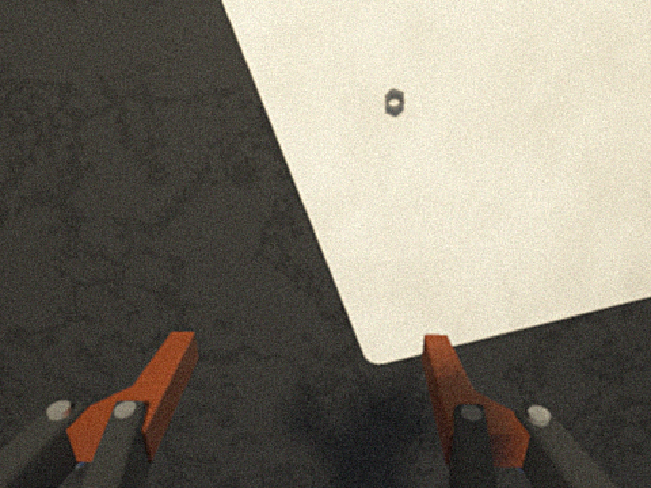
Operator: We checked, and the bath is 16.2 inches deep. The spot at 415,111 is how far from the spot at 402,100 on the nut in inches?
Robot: 0.6
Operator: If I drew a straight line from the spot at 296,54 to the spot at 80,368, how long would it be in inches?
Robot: 13.4
